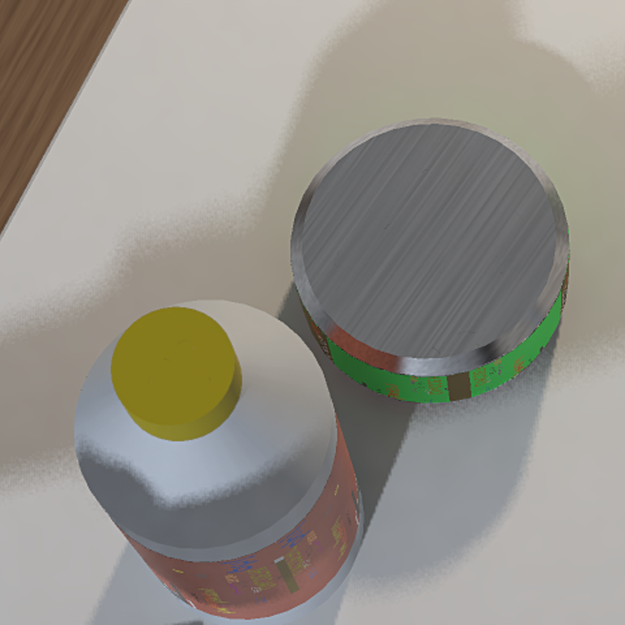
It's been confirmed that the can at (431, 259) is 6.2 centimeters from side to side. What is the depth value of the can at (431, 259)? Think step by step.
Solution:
True size ≈ 6.2 cm, as given
Endpoints: (291, 260), (568, 260)
Size in pixels = 568 − 291 = 277 px
Focal length ≈ 1970 px
Distance = focal length × true size / size in pixels = 1970 × 6.2 / 277 = 44.1 cm
